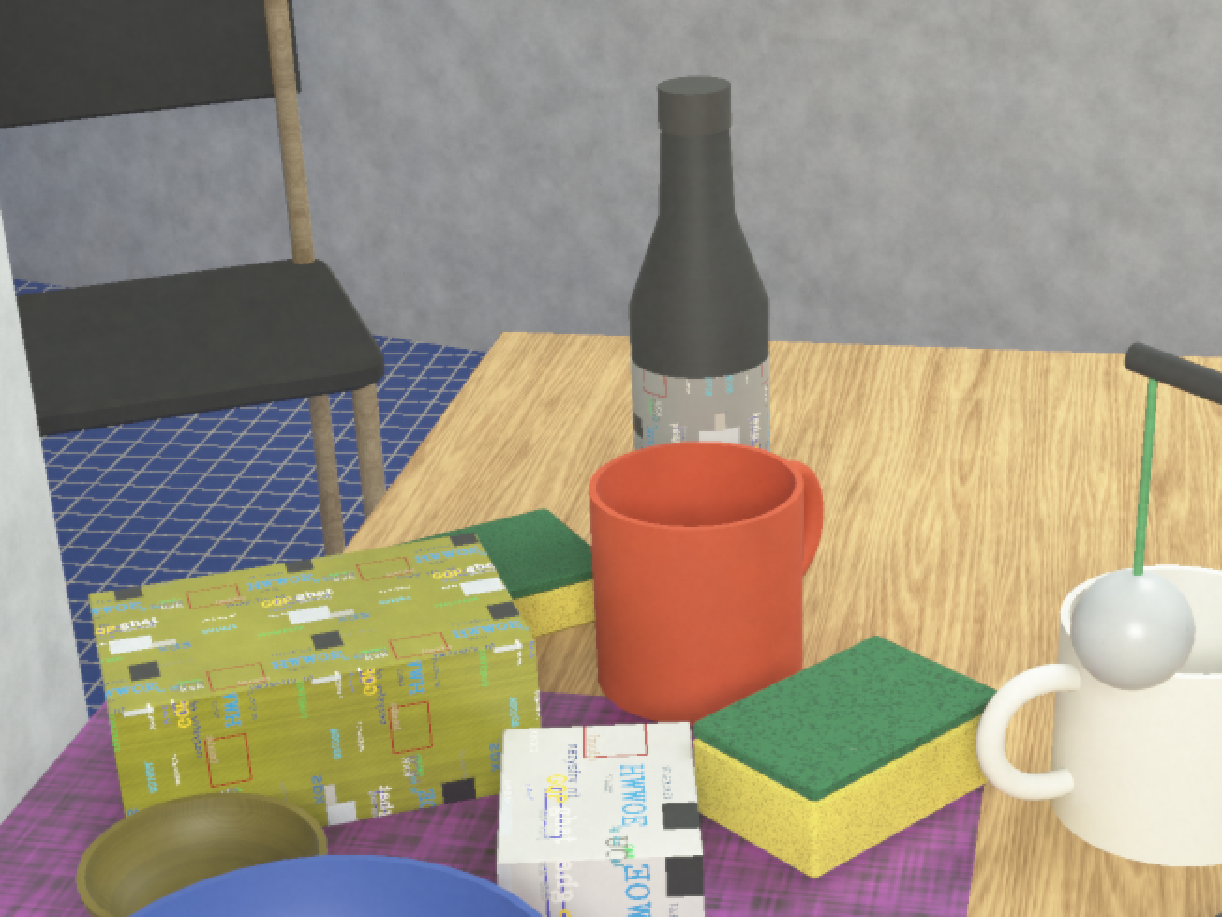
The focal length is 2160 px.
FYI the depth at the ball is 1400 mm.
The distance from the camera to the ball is 1400 mm.
